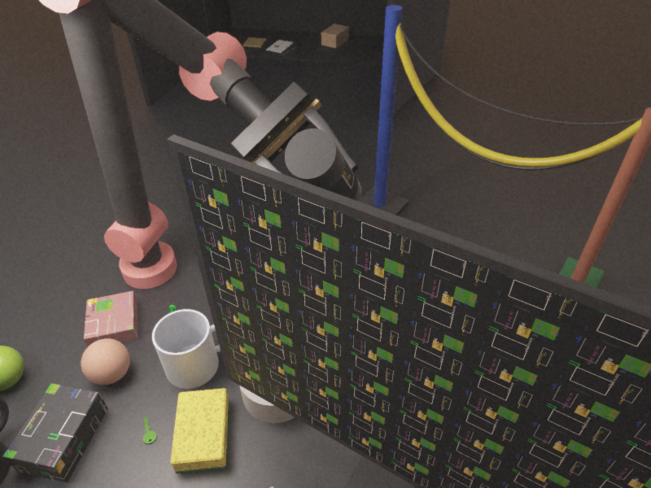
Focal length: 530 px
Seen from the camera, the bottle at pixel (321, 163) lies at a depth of 0.58 m.
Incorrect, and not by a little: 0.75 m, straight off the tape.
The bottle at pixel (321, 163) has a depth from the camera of 0.75 m.
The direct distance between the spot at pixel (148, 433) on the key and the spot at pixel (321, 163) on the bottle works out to 0.582 m.
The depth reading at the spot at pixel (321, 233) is 0.504 m.
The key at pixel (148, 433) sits 0.941 m from the camera.
